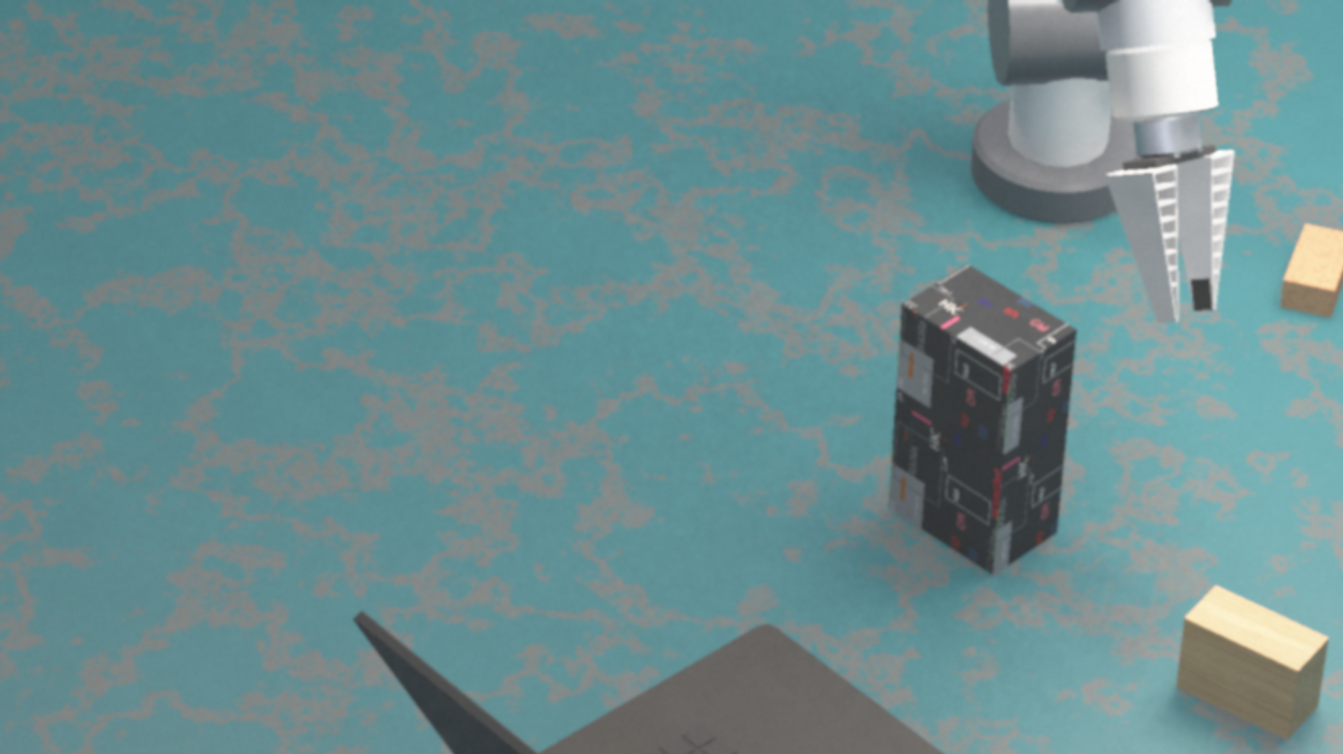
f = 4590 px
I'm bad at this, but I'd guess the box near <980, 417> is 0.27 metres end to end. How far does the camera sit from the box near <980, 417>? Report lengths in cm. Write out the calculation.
Physical span ≈ 19.2 cm
Endpoints: (966, 557), (992, 279)
Apparent span = √((992 − 966)² + (557 − 279)²) = 279 px
Distance from the camera = focal length × physical span ÷ apparent span = 4590 × 19.2 ÷ 279 = 315.9 cm
